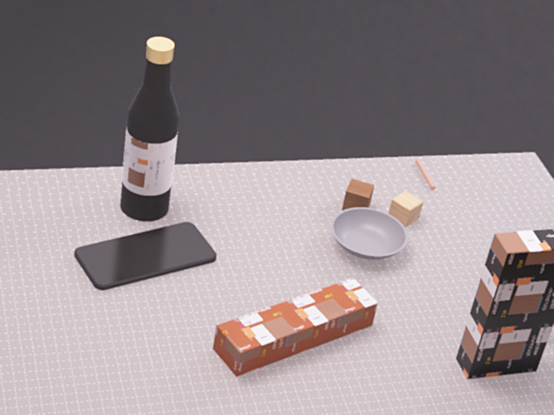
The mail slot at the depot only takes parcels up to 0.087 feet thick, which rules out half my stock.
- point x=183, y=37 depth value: 11 feet.
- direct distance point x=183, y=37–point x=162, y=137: 6 feet.
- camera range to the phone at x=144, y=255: 5 feet.
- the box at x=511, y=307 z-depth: 4 feet.
